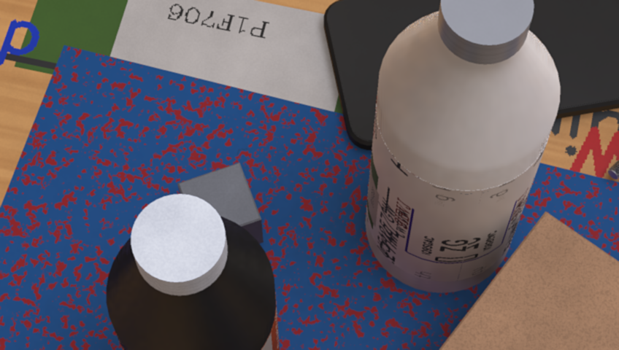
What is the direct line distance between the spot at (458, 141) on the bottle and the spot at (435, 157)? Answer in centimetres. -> 1.1 cm.
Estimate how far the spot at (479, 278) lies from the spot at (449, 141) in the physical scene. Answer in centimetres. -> 13.7 cm.
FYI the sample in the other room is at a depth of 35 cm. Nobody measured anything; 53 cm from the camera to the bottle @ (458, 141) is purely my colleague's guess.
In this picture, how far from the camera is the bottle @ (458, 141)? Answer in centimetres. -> 49.4 cm.
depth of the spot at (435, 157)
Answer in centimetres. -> 50.1 cm.
